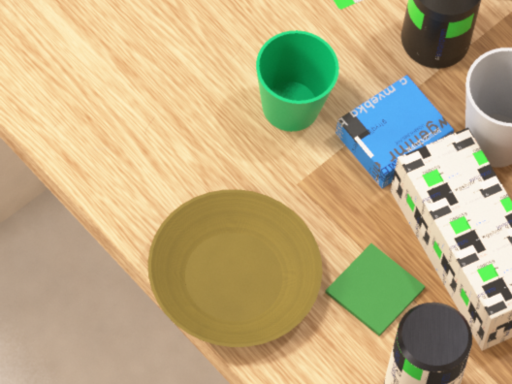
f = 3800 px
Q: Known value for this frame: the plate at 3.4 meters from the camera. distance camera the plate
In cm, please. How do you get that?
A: Distance = 340.0 cm (your figure)
Answer: 340.0 cm
